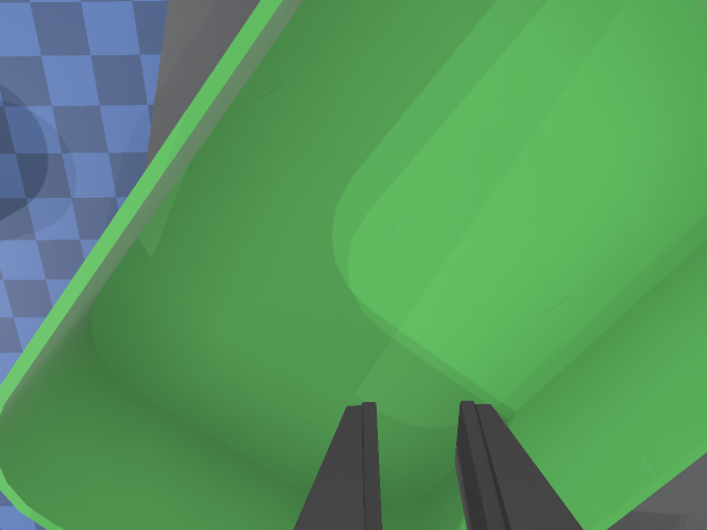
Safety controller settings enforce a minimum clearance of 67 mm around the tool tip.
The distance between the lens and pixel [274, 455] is 225 mm.
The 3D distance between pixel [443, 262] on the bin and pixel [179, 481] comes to 104 mm.
